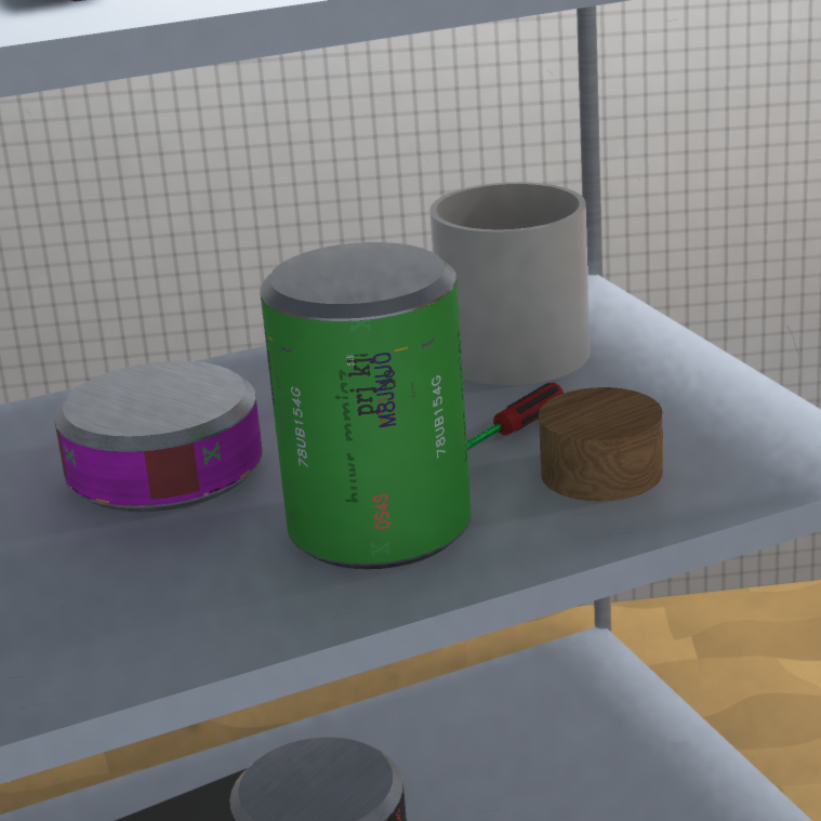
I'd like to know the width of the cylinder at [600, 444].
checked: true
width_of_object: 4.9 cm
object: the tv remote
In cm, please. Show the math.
Distance from the camera ≈ 71.4 cm
Opposite edges: (540, 444), (662, 444)
Apparent size = 662 - 540 = 122 px
Focal length ≈ 1730 px
Real size = distance from the camera × apparent size / focal length = 71.4 × 122 / 1730 = 5.0 cm
